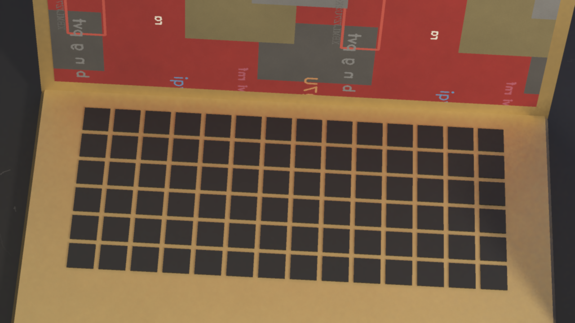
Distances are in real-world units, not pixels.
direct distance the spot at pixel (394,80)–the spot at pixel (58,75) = 21 cm
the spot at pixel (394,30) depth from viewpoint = 101 cm
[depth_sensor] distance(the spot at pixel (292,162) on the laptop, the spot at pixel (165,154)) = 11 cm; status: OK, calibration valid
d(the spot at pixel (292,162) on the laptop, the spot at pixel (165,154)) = 11 cm
